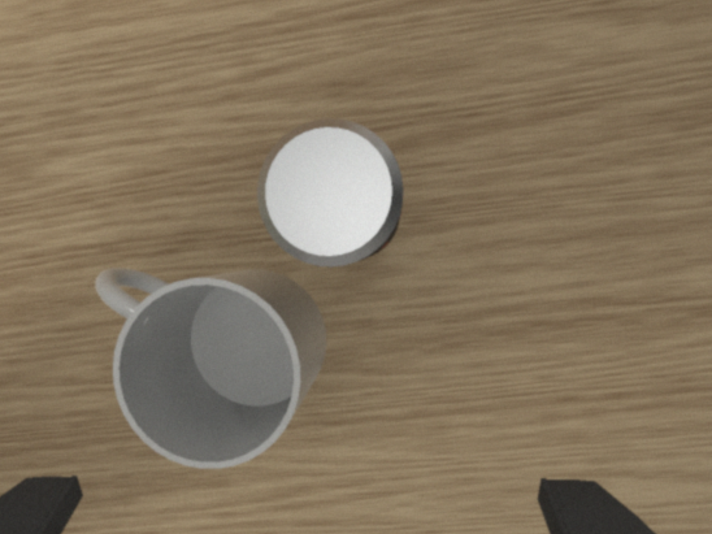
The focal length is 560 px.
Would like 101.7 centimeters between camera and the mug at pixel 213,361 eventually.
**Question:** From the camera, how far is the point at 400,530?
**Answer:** Roughly 33.6 centimeters.

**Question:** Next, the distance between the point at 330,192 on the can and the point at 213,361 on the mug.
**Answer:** Roughly 18 centimeters.

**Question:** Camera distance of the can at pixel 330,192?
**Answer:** Roughly 19.7 centimeters.

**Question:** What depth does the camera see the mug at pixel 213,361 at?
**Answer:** Roughly 33.6 centimeters.

